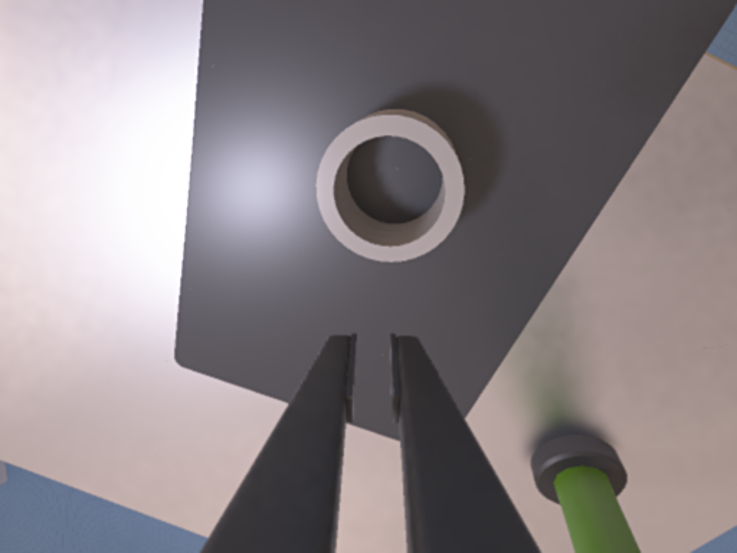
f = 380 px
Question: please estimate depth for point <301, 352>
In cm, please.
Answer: 39.6

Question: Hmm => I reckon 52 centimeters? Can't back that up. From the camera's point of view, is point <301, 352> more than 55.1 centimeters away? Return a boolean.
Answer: false

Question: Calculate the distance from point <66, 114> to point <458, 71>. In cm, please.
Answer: 31.6

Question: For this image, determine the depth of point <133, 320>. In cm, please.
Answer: 41.2

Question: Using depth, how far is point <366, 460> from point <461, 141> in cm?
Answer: 37.7

